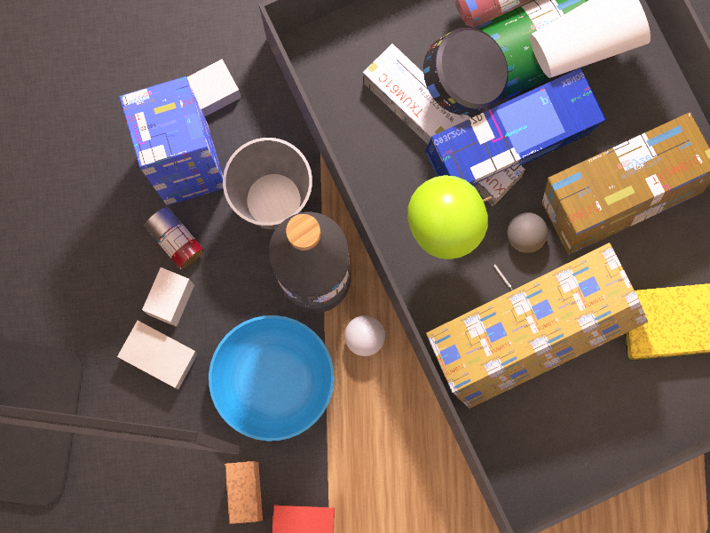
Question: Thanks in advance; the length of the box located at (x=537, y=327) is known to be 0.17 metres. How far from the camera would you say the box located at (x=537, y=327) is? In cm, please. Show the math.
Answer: Actual span ≈ 17.0 cm (given)
Opposite edges: (444, 371), (629, 282)
Span in pixels = √((629 − 444)² + (371 − 282)²) = 205 px
Focal length ≈ 1530 px
Distance = focal length × actual span ÷ span in pixels = 1530 × 17.0 ÷ 205 = 126.9 cm
